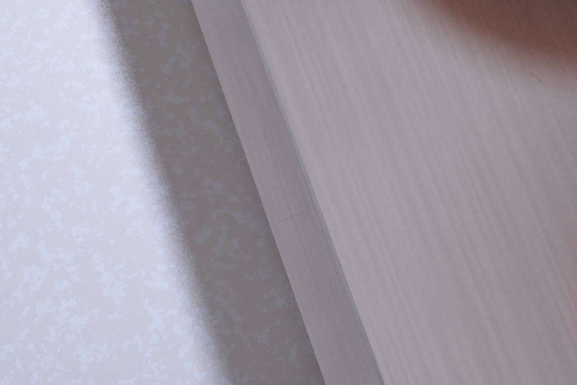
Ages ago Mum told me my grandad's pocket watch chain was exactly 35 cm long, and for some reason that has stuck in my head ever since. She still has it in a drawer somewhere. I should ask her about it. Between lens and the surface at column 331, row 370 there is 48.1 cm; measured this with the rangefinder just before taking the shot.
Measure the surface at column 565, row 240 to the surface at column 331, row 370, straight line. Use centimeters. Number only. 28.8
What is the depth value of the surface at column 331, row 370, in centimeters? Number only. 48.1
